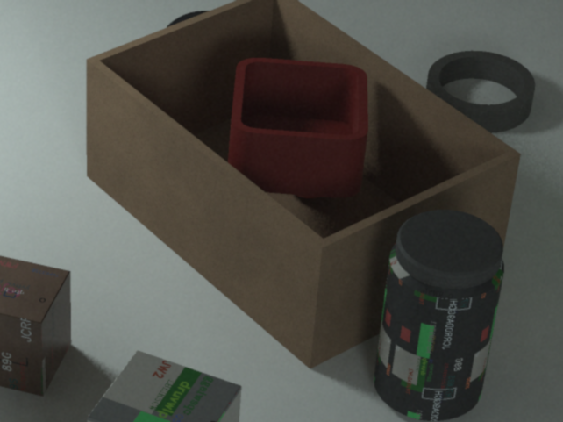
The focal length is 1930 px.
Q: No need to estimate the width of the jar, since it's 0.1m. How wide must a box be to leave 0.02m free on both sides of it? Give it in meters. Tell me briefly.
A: That comes to 0.14m.
